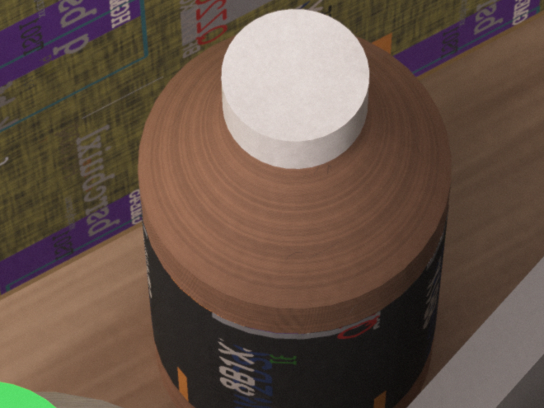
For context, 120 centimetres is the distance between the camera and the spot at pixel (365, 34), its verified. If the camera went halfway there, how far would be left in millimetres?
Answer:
600 mm
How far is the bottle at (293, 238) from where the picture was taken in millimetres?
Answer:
686 mm
